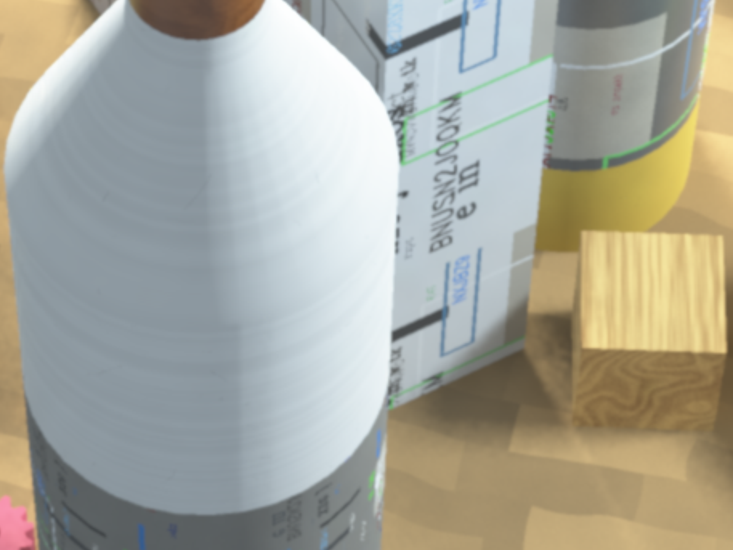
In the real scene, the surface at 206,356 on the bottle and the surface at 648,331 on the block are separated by 25.3 cm, point to point.
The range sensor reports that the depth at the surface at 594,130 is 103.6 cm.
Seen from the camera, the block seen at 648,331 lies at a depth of 102.1 cm.
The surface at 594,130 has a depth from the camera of 103.6 cm.
